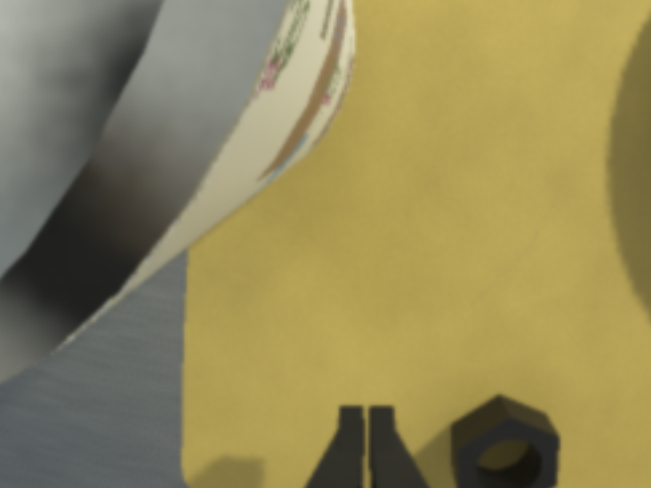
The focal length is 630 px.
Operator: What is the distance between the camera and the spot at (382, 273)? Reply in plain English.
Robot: Roughly 5.9 in from the viewpoint.
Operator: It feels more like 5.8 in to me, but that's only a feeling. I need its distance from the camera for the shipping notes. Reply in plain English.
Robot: Somewhere near 5.9 in.
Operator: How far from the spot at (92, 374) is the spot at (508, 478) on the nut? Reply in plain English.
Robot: The distance is about 4.5 in.
